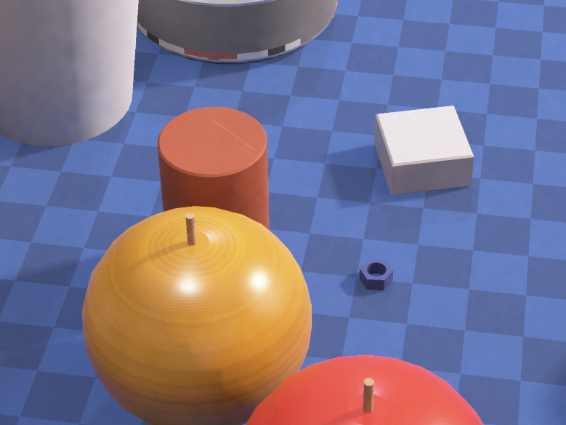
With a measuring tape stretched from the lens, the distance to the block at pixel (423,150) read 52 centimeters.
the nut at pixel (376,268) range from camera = 49.4 centimeters.
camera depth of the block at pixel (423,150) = 52 centimeters.
